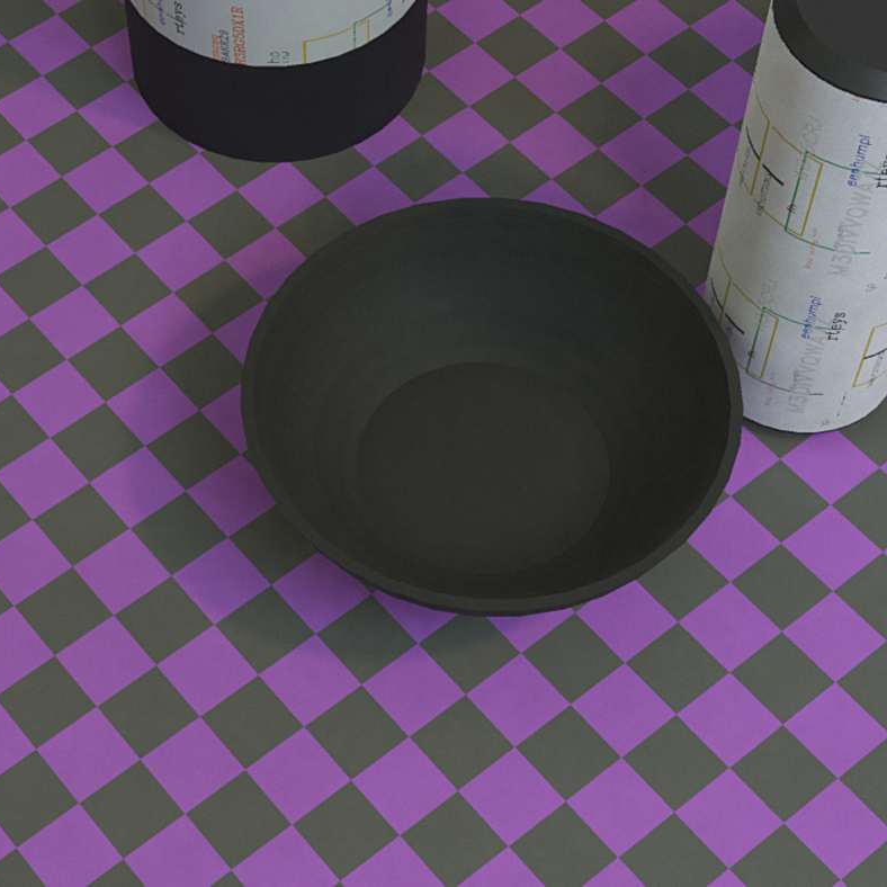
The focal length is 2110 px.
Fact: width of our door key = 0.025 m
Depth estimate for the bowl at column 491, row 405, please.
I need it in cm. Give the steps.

Physical span ~ 12.2 cm
Edges: (240, 406), (743, 406)
Apparent span = 743 - 240 = 503 px
Depth = focal length * physical span / apparent span = 2110 * 12.2 / 503 = 51.2 cm
